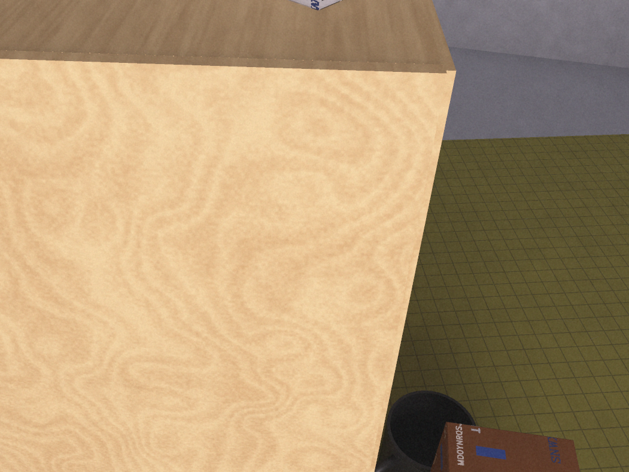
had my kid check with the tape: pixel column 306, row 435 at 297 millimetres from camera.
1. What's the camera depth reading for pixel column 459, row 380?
645 millimetres
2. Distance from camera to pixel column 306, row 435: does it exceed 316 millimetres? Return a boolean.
false
